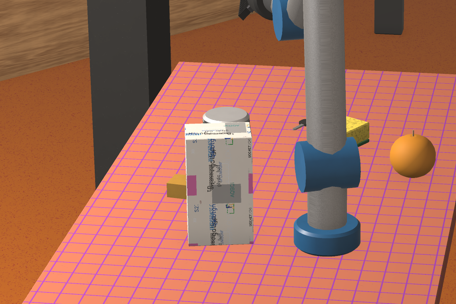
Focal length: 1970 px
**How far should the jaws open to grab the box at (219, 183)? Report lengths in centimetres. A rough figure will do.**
10 centimeters

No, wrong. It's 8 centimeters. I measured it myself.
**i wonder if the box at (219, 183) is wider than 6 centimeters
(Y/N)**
Y

